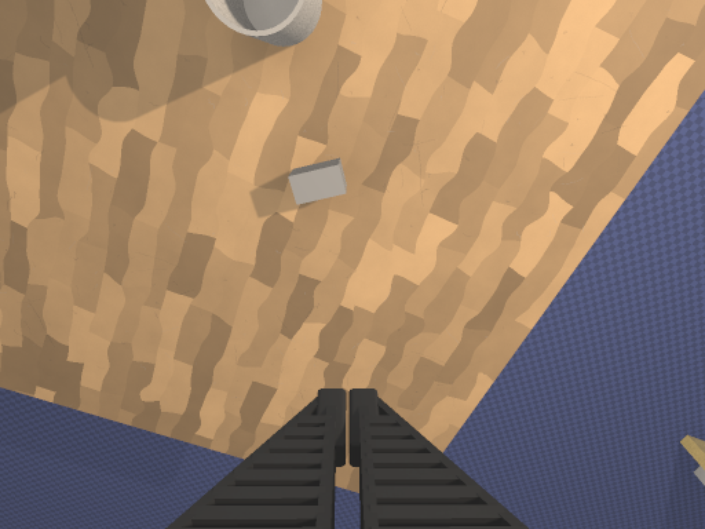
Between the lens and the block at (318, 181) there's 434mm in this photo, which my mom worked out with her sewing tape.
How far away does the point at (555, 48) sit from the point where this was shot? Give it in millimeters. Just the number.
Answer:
415
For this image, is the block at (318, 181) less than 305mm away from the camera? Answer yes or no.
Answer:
No.
